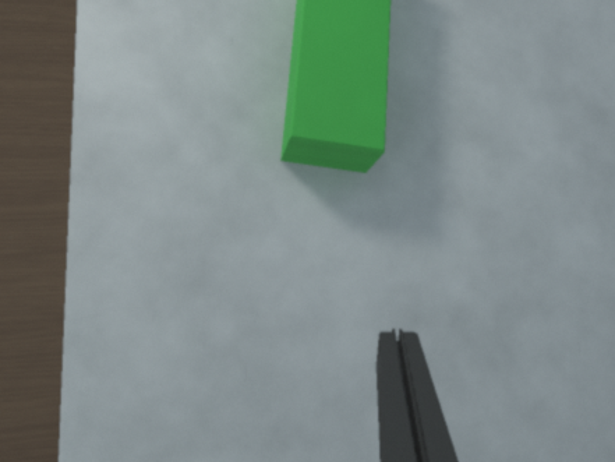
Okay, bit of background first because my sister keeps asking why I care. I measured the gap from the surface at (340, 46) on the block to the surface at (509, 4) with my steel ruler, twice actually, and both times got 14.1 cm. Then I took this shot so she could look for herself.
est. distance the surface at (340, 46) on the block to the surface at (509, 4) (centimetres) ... 14.1
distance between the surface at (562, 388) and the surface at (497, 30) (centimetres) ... 21.3
